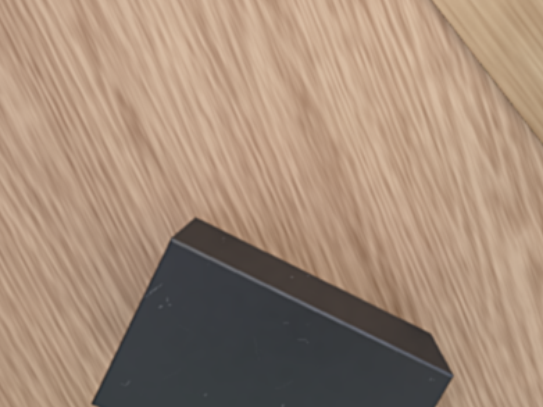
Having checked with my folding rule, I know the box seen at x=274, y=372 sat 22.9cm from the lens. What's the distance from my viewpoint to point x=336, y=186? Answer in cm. 26.6
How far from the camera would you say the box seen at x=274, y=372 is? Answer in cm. 22.9
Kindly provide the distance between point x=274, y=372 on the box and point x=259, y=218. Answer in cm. 7
